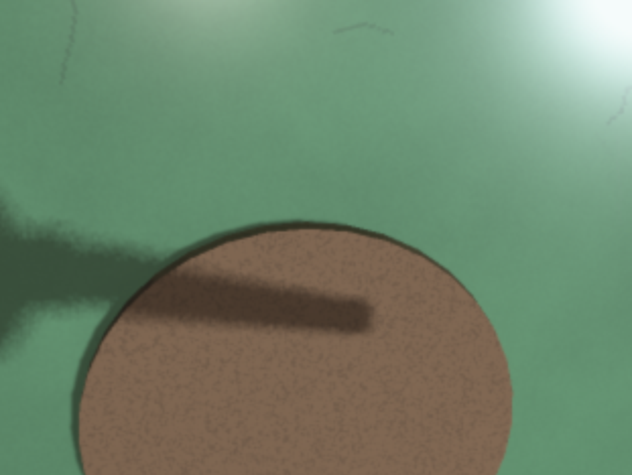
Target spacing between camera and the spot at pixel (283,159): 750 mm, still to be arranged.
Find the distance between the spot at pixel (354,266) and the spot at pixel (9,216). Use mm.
66
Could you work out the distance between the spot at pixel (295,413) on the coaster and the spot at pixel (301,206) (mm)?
44
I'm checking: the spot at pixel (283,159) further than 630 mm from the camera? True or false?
False.
